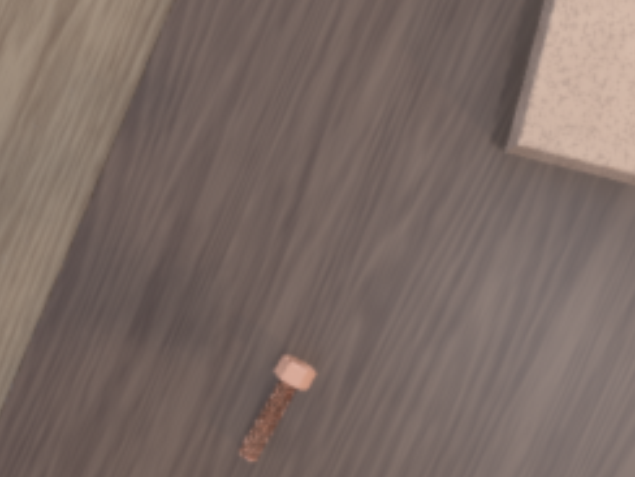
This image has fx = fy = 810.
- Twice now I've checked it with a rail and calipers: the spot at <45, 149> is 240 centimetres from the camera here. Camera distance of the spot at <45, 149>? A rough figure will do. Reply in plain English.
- The z-distance from the camera to the spot at <45, 149> is 240 centimetres.
